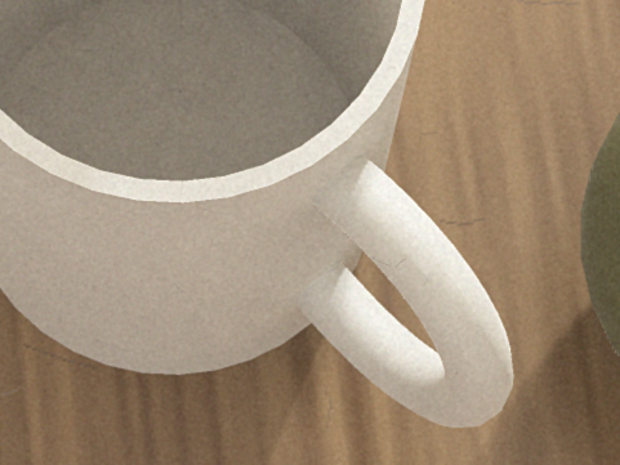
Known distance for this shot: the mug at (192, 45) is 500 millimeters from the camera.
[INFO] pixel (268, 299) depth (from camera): 454 millimeters
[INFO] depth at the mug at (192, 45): 500 millimeters
